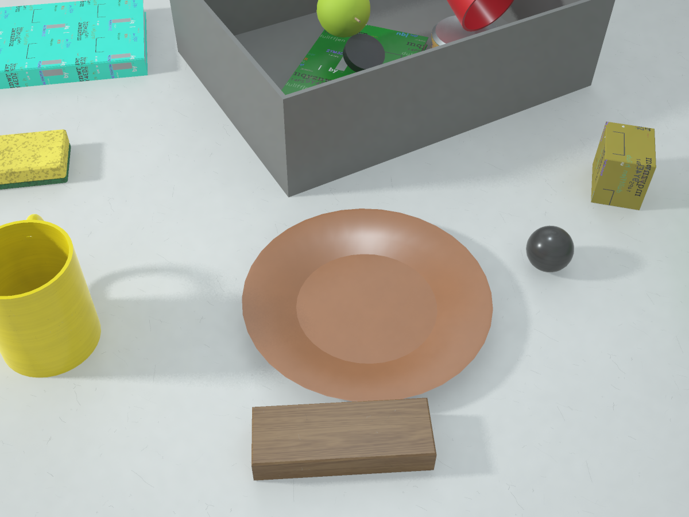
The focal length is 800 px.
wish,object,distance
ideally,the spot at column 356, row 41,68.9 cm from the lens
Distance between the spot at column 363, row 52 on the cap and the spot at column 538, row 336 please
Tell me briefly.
About 41.1 cm apart.
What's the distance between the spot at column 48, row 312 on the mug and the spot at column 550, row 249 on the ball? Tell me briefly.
Around 42.4 cm, point to point.
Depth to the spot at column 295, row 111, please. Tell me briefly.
About 73.3 cm from the camera.
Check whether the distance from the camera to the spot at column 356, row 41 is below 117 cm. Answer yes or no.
yes
